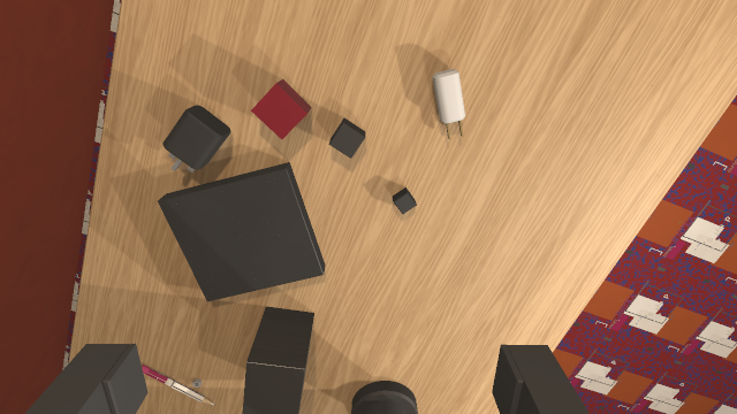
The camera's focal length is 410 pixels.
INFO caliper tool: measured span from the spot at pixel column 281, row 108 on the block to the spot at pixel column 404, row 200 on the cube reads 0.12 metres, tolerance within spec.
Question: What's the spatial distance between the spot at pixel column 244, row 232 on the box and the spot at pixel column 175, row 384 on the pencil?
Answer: ~0.202 metres

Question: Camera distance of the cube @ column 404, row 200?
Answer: ~0.336 metres

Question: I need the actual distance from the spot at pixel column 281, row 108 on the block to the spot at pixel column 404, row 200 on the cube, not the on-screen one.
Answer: 0.12 metres

